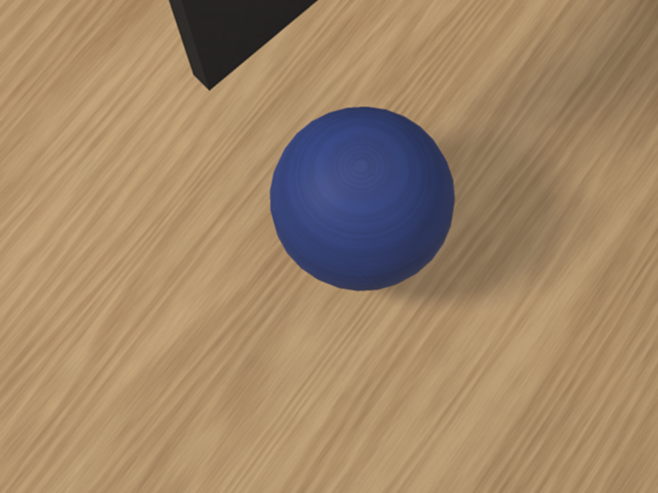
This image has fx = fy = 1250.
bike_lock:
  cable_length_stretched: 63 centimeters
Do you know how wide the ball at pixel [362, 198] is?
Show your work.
Depth ≈ 43.8 cm
Opposite edges: (281, 242), (442, 155)
Span in pixels = √((442 - 281)² + (242 - 155)²) = 183 px
Actual span = depth × span in pixels / focal length = 43.8 × 183 / 1250 = 6.4 cm
